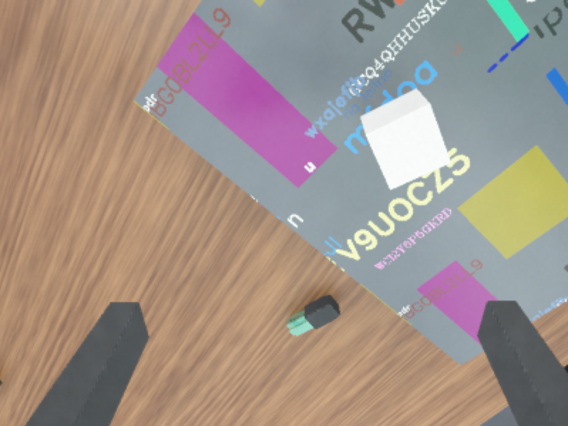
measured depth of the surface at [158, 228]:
0.259 m
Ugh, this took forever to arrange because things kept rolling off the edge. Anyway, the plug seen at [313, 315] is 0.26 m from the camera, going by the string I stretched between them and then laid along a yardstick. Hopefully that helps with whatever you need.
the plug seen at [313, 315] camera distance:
0.26 m
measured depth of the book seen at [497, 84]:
0.179 m
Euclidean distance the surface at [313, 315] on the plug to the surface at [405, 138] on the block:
0.134 m
